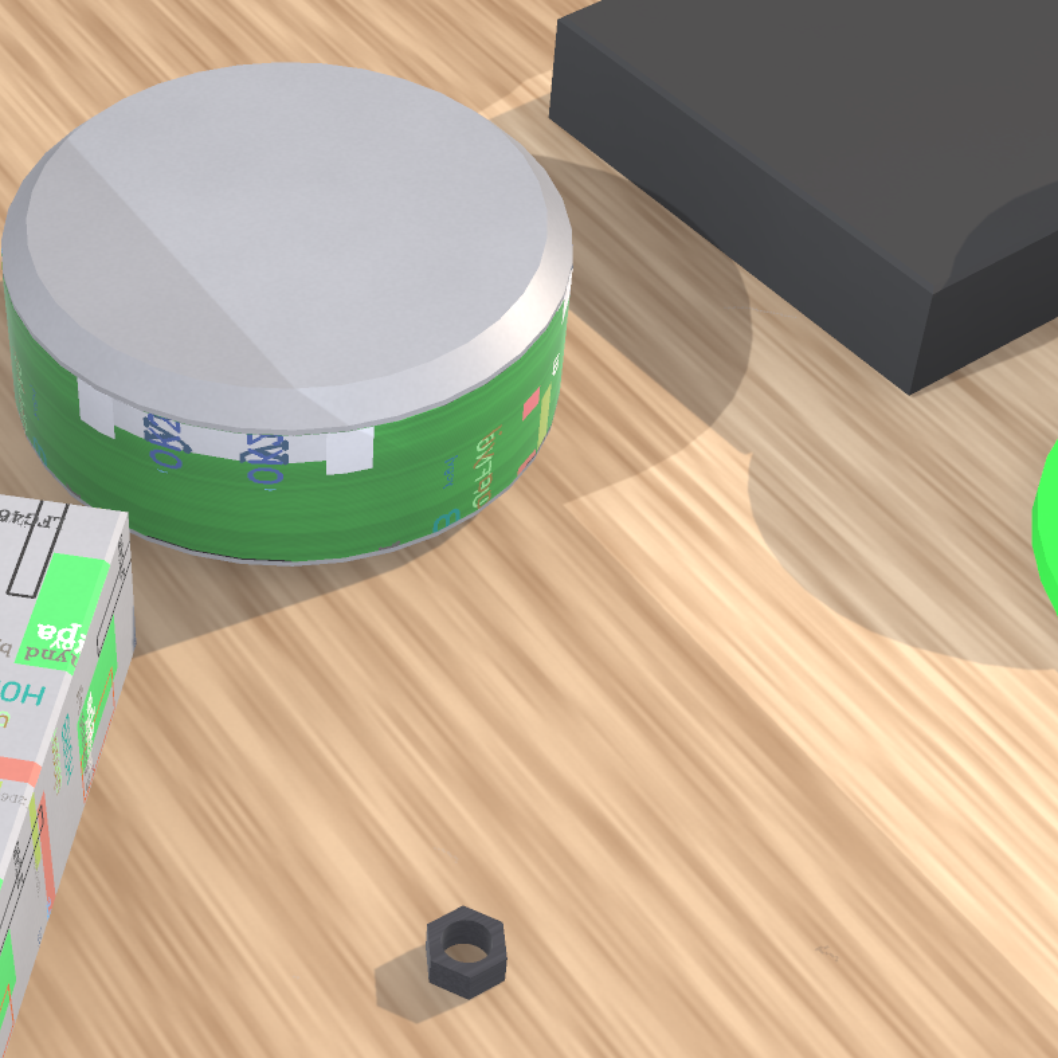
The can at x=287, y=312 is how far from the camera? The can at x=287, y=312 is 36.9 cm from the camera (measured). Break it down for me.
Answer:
Distance: about 36.9 cm, as given
No estimate is needed, so the answer is 36.9 cm.
